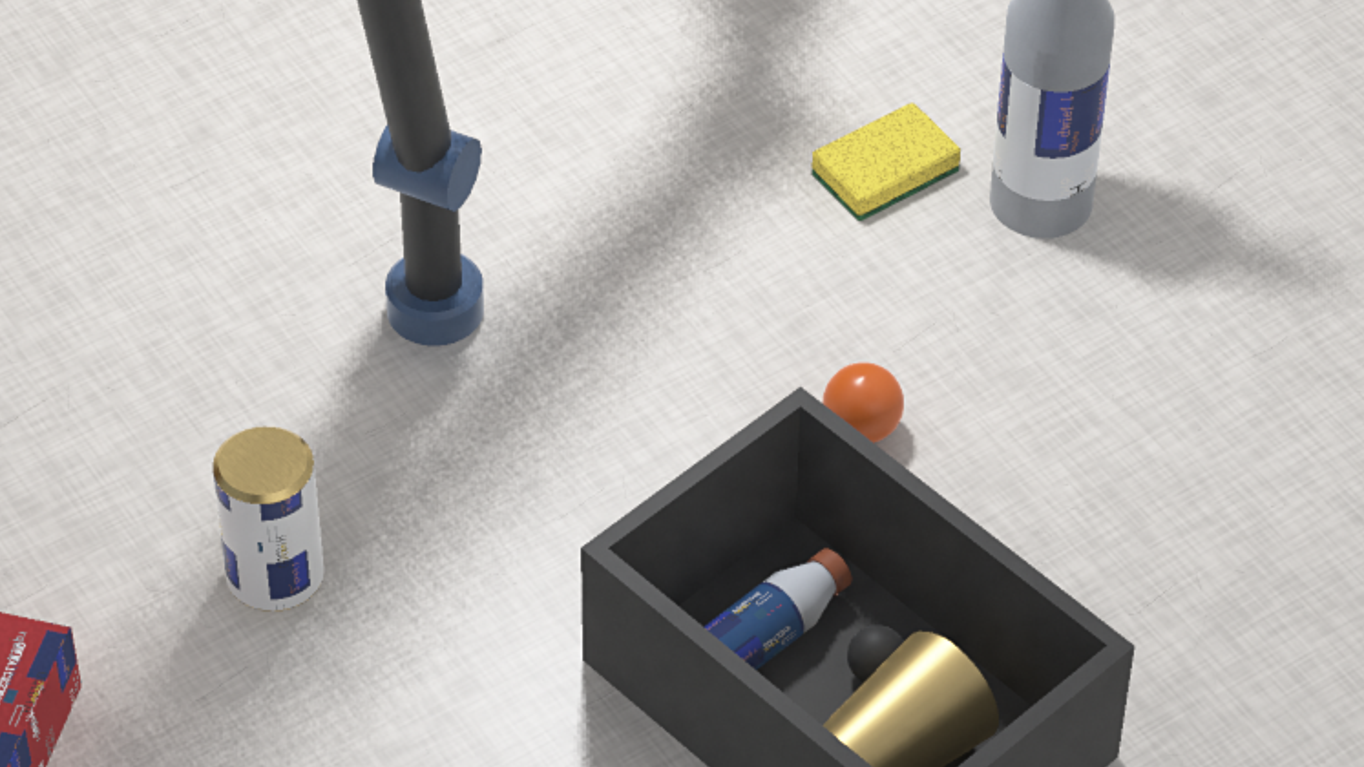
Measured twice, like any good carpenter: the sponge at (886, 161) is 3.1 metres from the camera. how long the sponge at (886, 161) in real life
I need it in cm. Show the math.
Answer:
Depth ≈ 310.0 cm (your figure)
Opposite edges: (828, 190), (943, 133)
Size in the image = √((943 − 828)² + (190 − 133)²) = 128 px
Focal length ≈ 4120 px
Real size = depth × size in the image ÷ focal length = 310.0 × 128 ÷ 4120 = 9.6 cm
